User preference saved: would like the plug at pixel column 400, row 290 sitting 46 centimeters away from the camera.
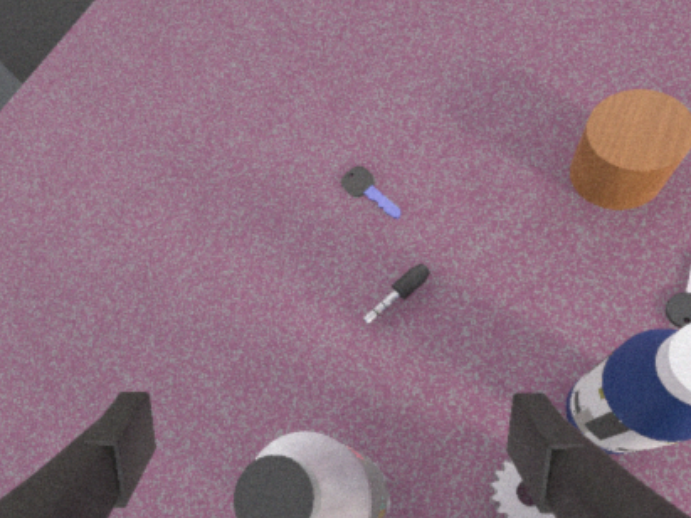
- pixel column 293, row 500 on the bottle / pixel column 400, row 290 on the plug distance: 19 centimeters
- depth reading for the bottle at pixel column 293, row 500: 18 centimeters
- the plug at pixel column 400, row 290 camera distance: 36 centimeters
